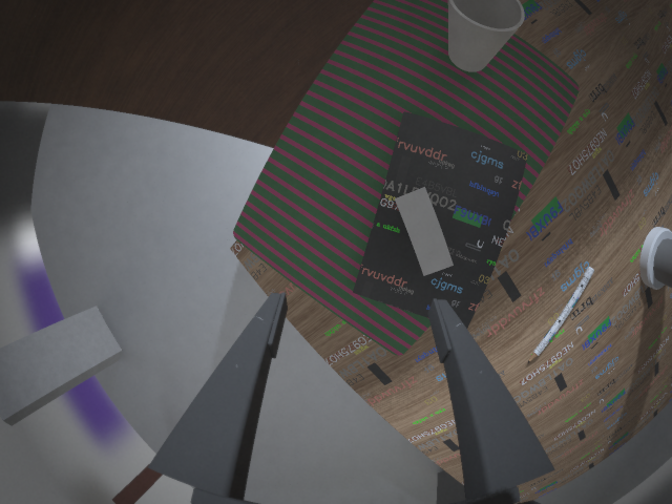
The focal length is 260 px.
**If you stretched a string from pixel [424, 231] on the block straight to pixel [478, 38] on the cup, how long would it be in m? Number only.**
0.19

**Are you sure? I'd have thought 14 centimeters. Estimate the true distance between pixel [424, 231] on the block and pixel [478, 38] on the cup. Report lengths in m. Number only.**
0.19

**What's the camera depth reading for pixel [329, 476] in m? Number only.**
1.36

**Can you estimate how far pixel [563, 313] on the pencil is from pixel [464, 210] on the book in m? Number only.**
0.194

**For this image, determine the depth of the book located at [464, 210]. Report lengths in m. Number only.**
0.247

